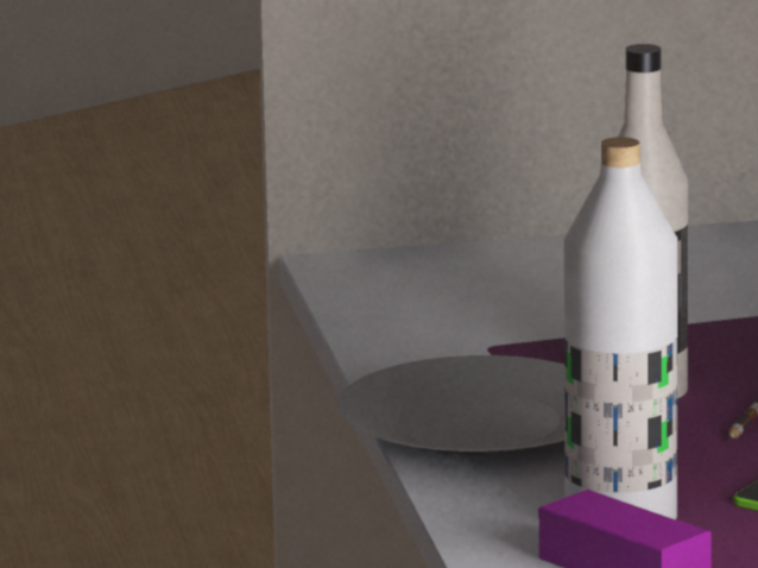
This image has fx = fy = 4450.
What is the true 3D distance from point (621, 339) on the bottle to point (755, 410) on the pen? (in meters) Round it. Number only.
0.3
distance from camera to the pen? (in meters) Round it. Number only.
3.7
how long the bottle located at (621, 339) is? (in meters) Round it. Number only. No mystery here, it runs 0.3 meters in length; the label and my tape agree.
0.3
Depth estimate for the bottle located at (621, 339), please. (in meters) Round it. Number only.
3.6
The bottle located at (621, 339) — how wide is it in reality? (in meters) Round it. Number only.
0.1
